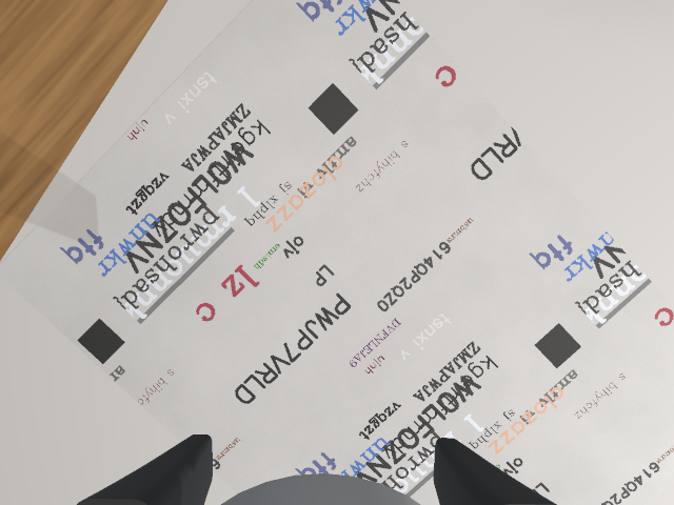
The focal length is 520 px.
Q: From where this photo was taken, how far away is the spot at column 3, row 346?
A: Approx. 240 mm.
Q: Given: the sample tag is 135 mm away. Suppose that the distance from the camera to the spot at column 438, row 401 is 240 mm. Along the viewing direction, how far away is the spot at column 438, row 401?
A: 240 mm.
